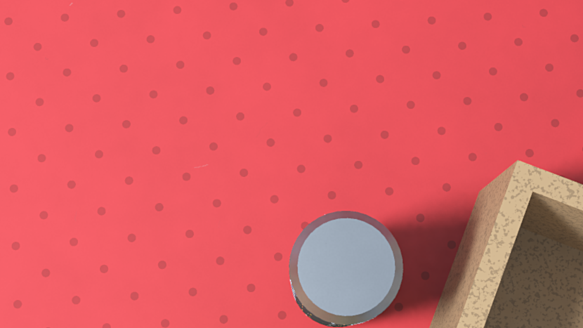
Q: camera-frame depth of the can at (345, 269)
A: Close to 53 cm.
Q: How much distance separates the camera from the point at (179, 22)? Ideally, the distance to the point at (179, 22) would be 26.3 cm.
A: It's 68.7 cm away.
